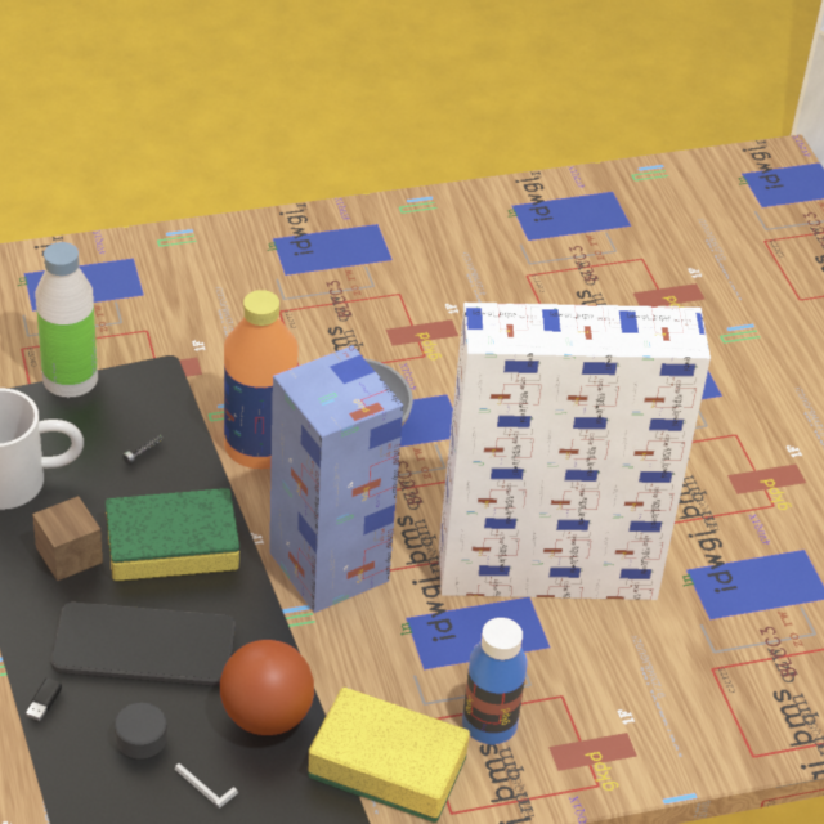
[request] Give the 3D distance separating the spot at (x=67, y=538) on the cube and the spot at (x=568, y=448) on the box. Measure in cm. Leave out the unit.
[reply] 42
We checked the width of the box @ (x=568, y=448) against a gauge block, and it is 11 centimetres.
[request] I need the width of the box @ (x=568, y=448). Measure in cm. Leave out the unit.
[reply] 11
